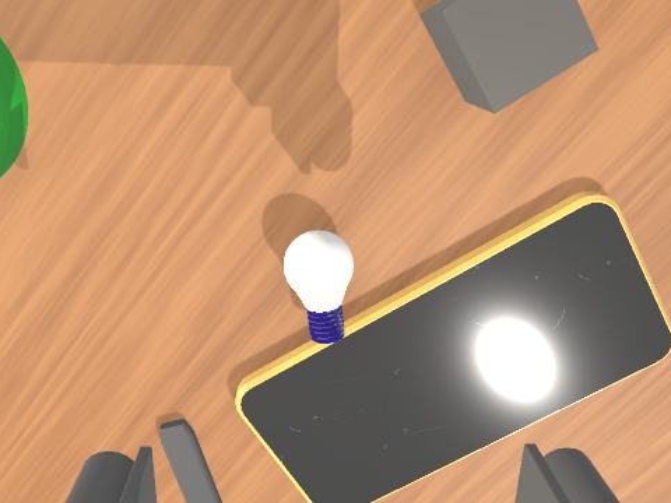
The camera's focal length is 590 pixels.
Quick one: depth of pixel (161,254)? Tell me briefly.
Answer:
7.8 inches from the camera.
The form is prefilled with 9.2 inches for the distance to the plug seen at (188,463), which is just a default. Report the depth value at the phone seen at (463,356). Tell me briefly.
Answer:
Estimated at 8.2 inches.
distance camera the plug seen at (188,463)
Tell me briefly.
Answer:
I'd estimate 8.7 inches.
